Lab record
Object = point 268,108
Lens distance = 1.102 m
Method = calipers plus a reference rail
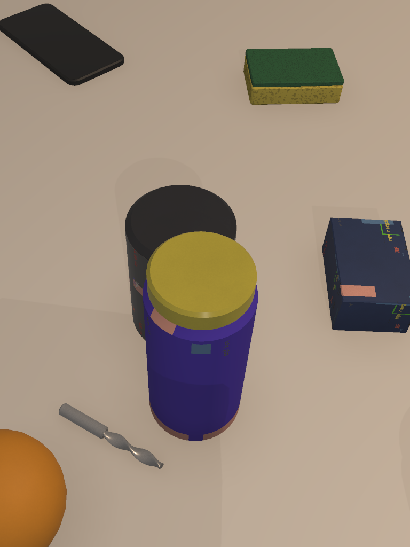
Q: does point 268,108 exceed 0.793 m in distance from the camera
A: yes
